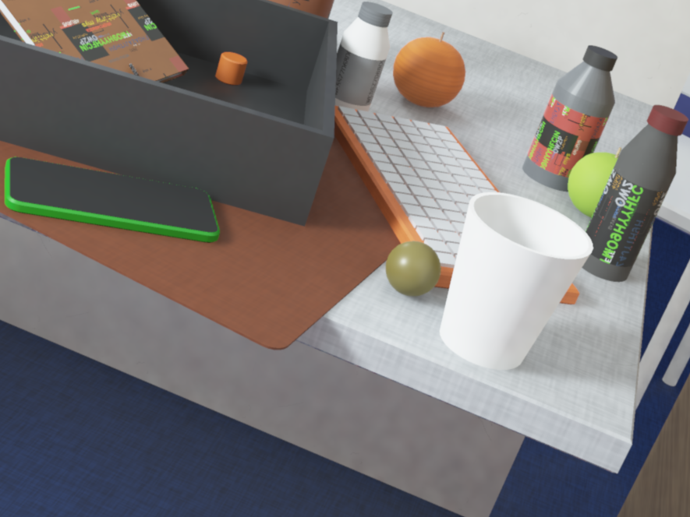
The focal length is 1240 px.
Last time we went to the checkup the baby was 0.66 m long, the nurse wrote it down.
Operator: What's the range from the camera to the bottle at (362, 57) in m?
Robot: 1.15 m
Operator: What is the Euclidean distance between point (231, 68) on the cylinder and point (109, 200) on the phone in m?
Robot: 0.313 m
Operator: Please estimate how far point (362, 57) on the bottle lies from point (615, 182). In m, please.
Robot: 0.279 m
